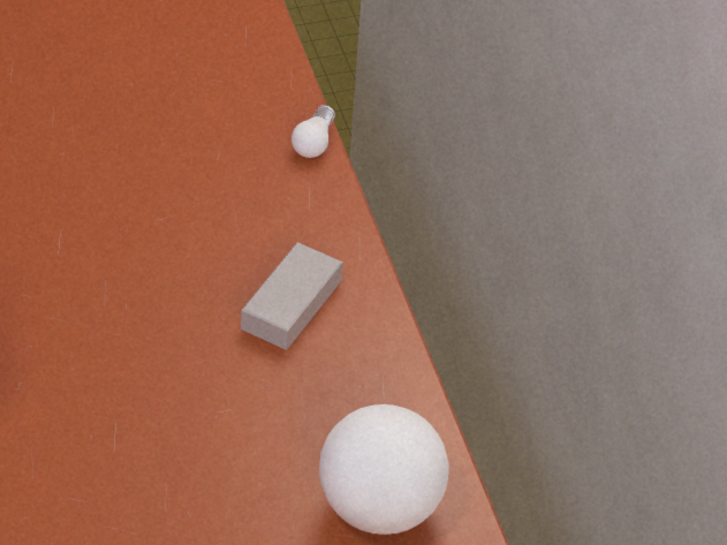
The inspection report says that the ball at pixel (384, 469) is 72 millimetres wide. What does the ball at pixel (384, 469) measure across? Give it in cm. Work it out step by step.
Actual size = 7.2 cm (your figure)
Answer: 7.2 cm
